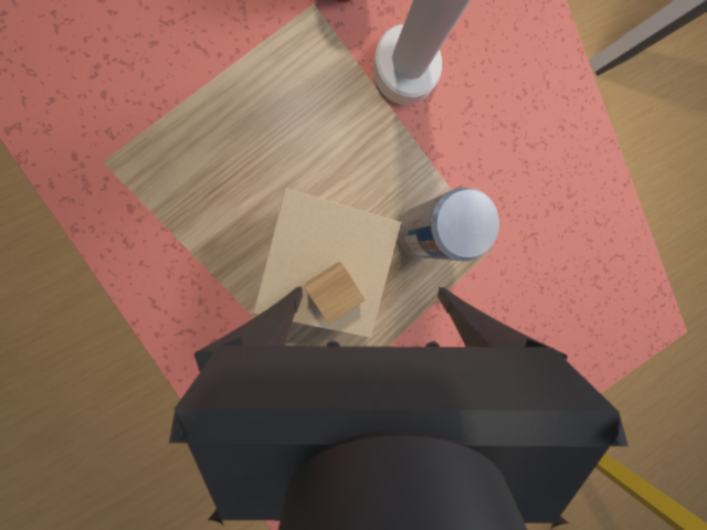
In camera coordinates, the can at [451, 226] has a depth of 23.8 cm.
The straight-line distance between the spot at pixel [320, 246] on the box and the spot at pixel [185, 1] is 34 cm.
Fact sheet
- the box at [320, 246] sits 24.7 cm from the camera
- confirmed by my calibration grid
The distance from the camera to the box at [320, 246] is 24.7 cm.
